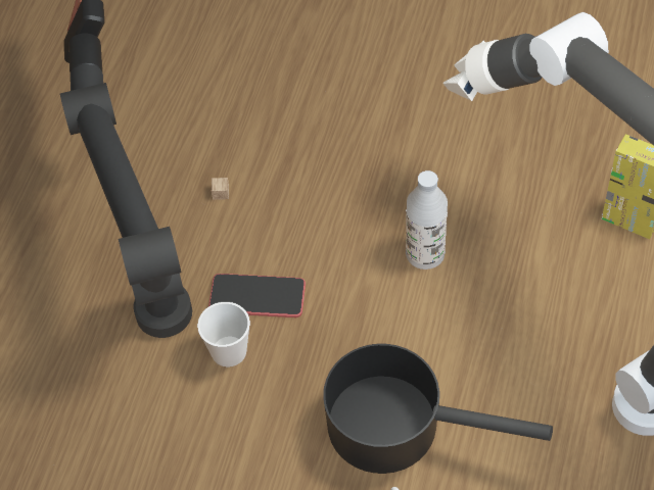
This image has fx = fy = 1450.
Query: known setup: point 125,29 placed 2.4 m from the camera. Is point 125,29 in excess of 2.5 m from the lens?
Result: no
